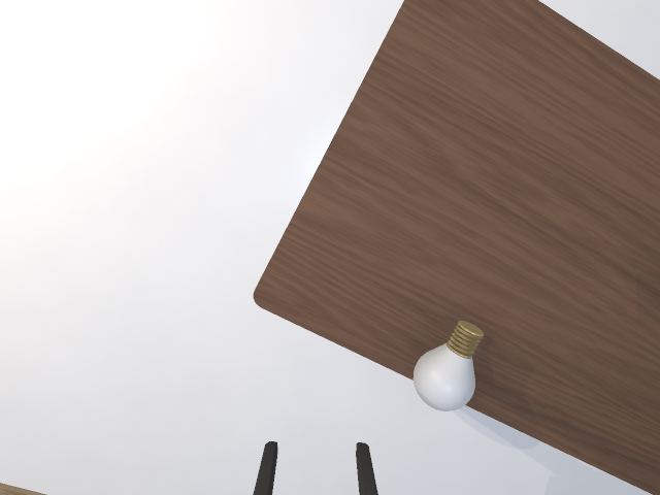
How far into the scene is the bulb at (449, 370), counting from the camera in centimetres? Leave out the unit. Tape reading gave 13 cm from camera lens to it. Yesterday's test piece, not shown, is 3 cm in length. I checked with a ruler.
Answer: 13
